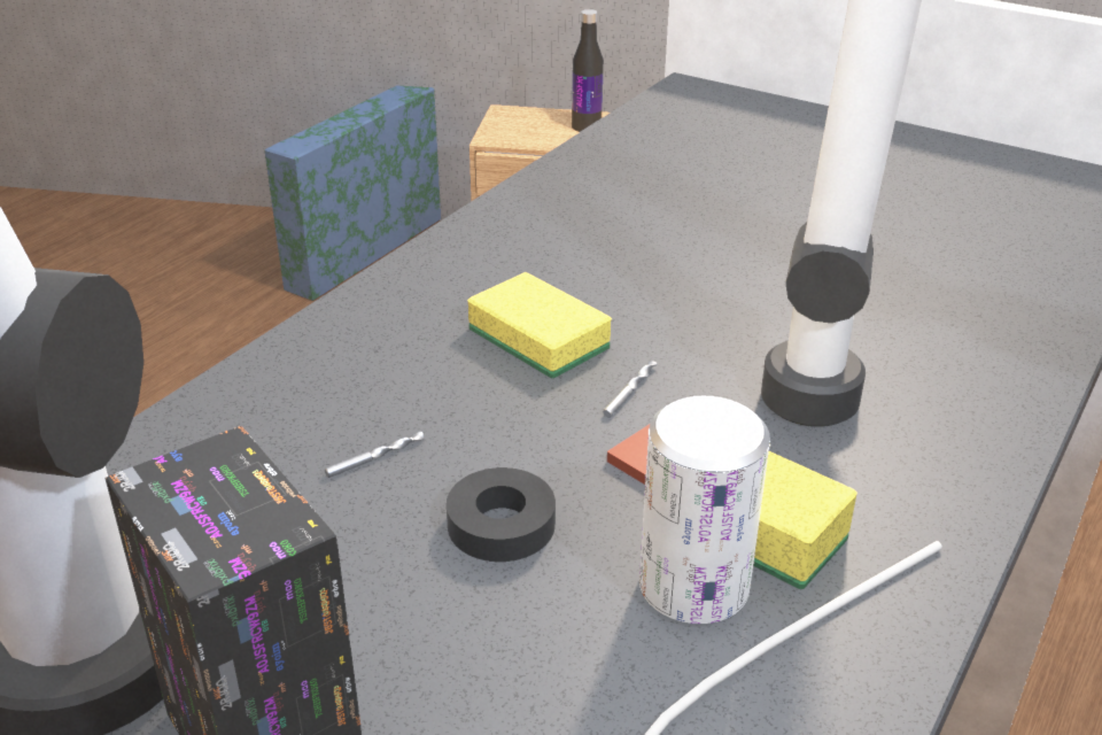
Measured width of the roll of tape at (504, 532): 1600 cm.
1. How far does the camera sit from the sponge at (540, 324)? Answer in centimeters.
90.9 cm.
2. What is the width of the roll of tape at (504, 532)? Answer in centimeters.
That 1600 cm doesn't fit this picture. I'd estimate 6.7 cm.
